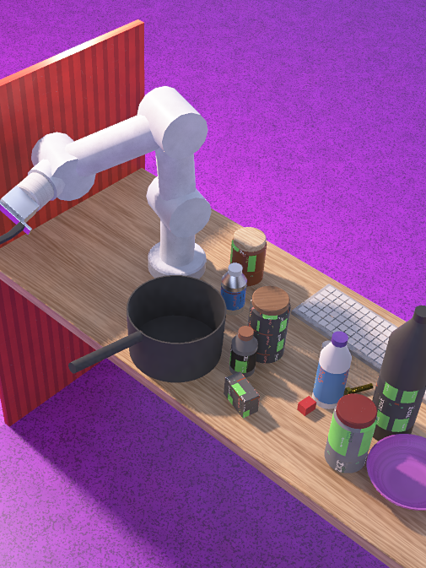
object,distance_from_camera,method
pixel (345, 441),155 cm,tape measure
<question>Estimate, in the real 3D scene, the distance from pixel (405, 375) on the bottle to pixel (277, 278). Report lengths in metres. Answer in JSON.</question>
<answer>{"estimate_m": 0.54}</answer>
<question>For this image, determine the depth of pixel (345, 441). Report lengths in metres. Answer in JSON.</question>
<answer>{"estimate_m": 1.55}</answer>
